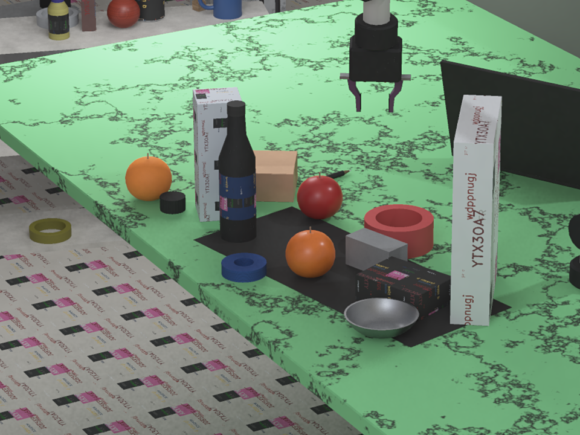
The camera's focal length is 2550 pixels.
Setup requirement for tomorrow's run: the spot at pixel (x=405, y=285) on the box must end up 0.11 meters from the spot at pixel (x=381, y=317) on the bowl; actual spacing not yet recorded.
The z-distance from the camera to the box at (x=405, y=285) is 3.9 meters.
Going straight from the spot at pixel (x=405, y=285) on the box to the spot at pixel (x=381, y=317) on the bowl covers 0.06 meters.
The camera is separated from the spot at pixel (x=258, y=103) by 4.75 meters.
